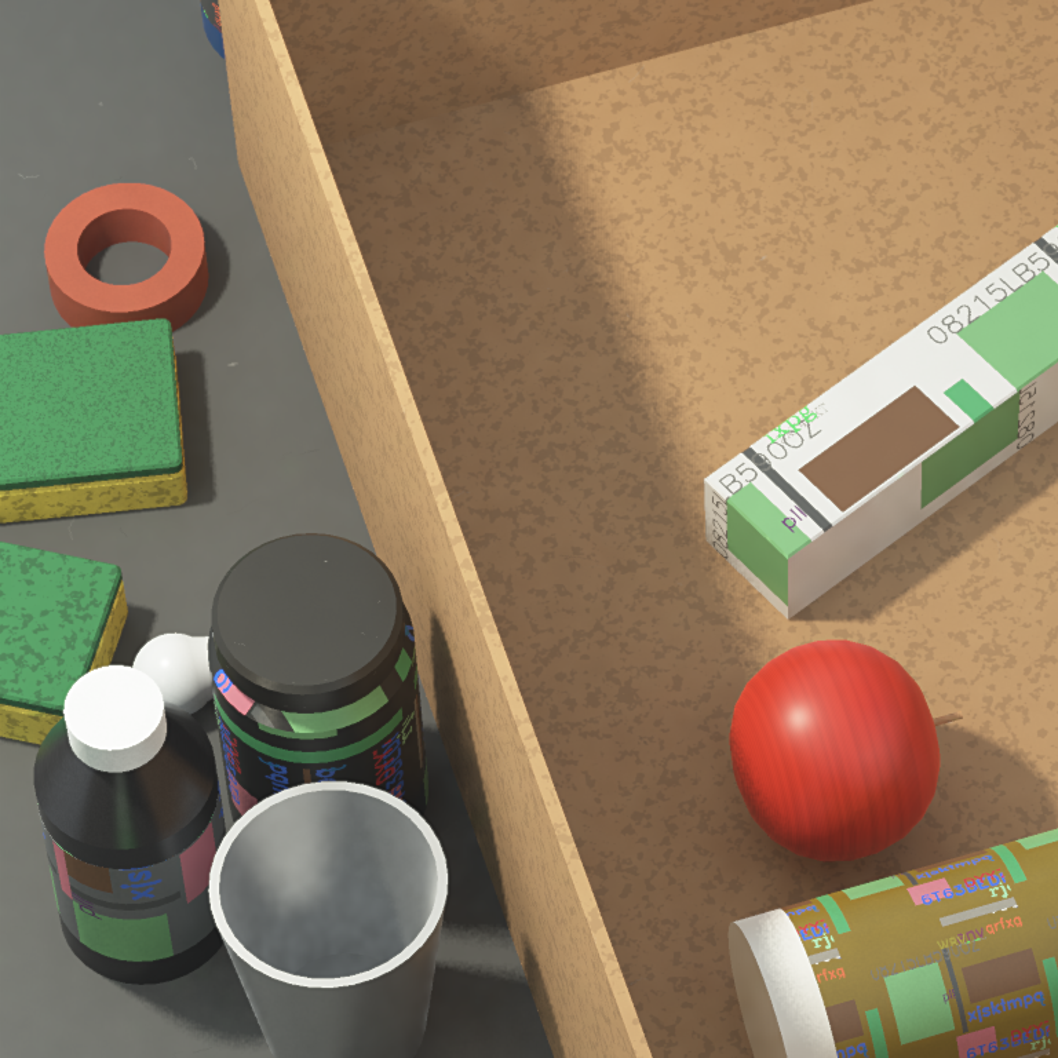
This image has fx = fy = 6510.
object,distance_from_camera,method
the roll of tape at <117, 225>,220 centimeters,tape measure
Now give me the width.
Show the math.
Depth = 220.0 cm (as stated)
Opposite edges: (44, 252), (205, 259)
Span in pixels = √((205 − 44)² + (259 − 252)²) = 161 px
Actual span = depth × span in pixels / focal length = 220.0 × 161 / 6510 = 5.4 cm
